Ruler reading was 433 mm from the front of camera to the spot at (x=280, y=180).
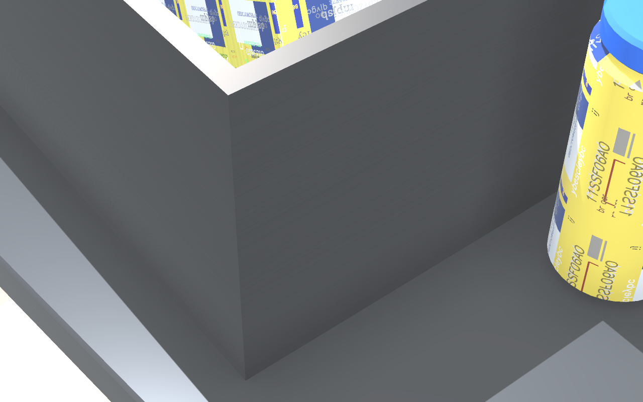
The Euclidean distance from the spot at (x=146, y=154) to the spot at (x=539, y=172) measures 189 mm.
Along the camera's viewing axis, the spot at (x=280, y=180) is 433 mm out.
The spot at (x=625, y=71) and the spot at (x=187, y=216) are 176 mm apart.
